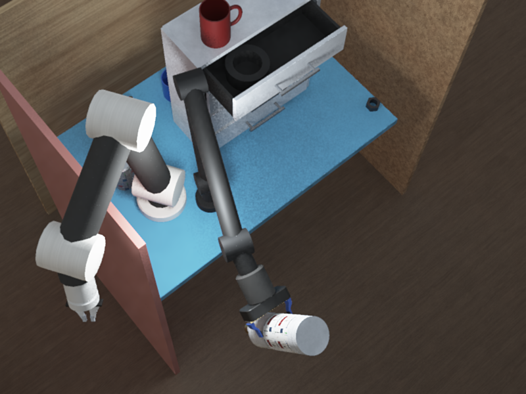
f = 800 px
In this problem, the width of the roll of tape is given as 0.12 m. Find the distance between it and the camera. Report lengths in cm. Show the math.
Physical size ≈ 12.0 cm (from the question)
Opposite edges: (226, 78), (265, 52)
Size in pixels = √((265 - 226)² + (78 - 52)²) = 47 px
Distance from the camera = focal length × physical size / size in pixels = 800 × 12.0 / 47 = 204.3 cm
